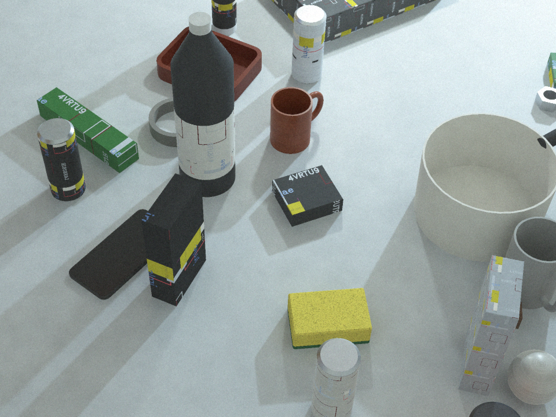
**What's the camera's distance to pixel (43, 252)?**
53.9 in.

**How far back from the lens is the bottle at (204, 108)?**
51.3 in.

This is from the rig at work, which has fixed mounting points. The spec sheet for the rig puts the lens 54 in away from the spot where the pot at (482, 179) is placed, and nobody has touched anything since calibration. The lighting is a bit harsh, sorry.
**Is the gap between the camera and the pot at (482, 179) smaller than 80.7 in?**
Yep.

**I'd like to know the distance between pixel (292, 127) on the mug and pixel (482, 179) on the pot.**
11.4 in.

